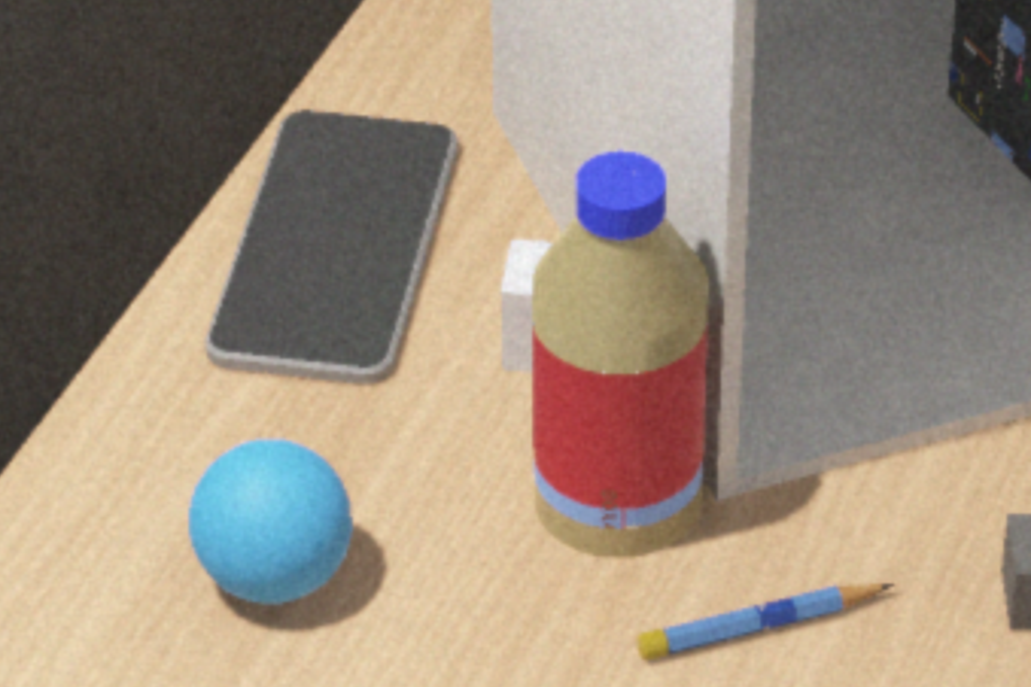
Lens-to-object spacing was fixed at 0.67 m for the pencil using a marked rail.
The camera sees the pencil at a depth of 0.67 m.
